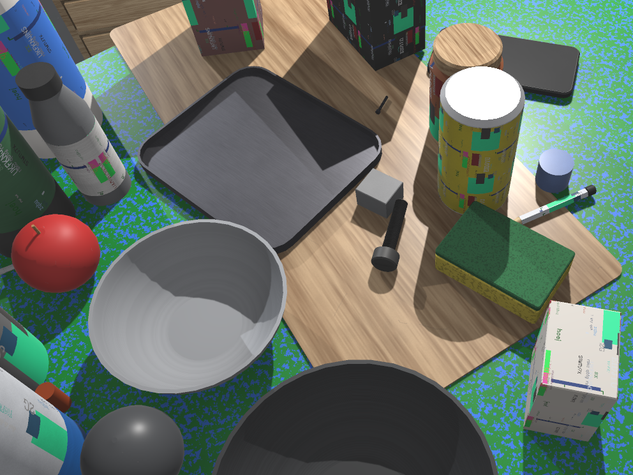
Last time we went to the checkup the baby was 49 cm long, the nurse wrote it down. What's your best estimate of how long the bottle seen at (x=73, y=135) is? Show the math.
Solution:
Depth ≈ 56.3 cm
Edges: (26, 65), (119, 199)
Span in pixels = sqrt((119 - 26)^2 + (199 - 65)^2) = 163 px
Focal length ≈ 660 px
True span = depth * span in pixels / focal length = 56.3 * 163 / 660 = 13.9 cm
